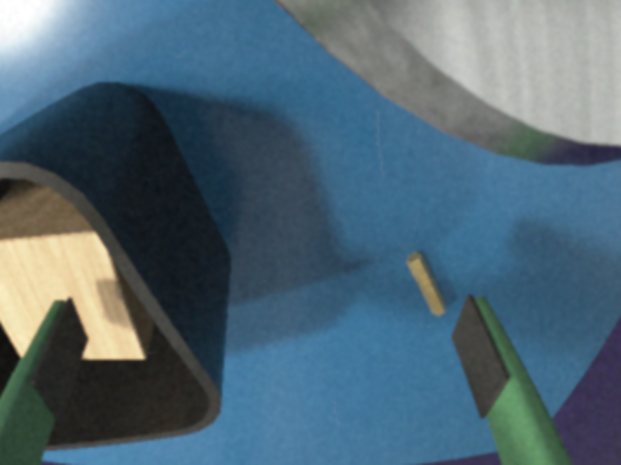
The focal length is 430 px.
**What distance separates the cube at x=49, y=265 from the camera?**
~11 cm

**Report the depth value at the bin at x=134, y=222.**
~10 cm

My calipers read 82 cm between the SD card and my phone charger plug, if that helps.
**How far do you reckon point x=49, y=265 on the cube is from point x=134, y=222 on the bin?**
~4 cm

